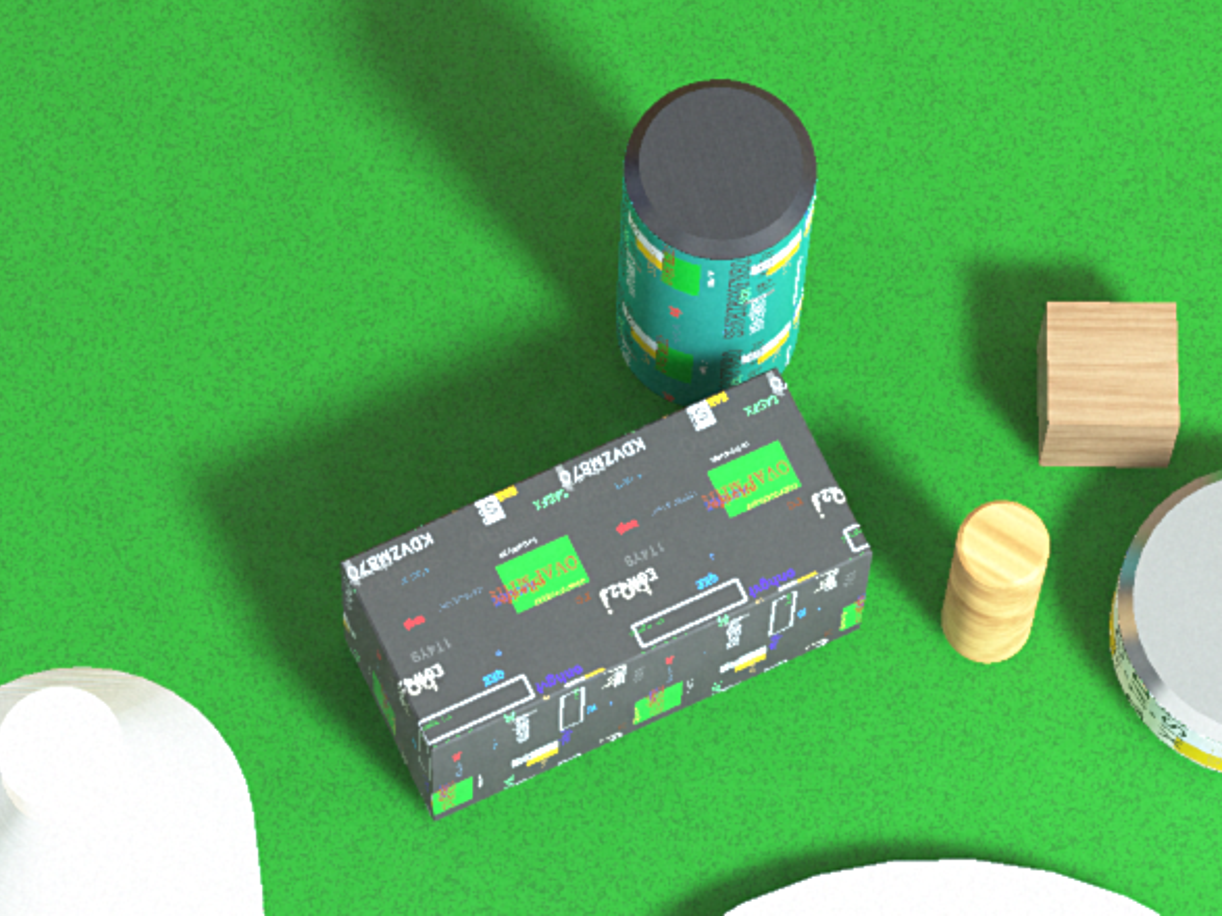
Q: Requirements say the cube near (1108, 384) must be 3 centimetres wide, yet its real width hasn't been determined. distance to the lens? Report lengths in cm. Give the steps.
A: Physical span ~ 4.0 cm
Endpoints: (1037, 385), (1177, 385)
Apparent span = 1177 - 1037 = 140 px
Focal length ~ 6940 px
Depth = focal length * physical span / apparent span = 6940 * 4.0 / 140 = 198.3 cm
